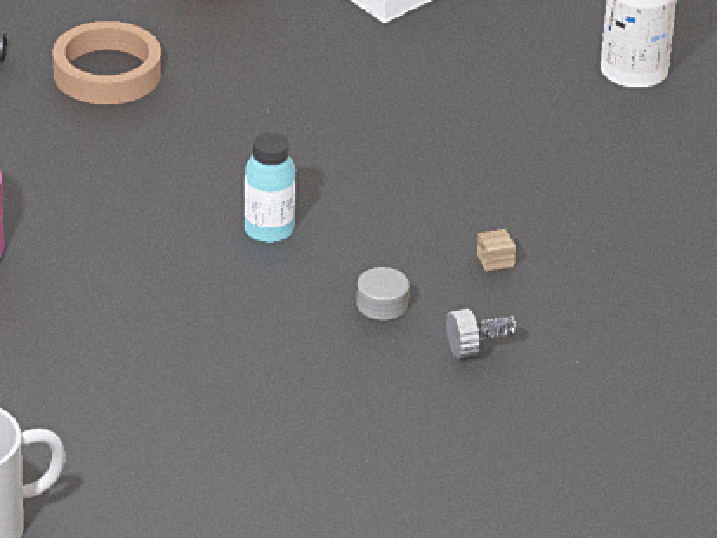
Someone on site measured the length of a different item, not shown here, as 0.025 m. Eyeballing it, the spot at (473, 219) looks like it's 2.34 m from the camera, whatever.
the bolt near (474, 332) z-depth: 2.78 m
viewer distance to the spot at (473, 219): 2.95 m
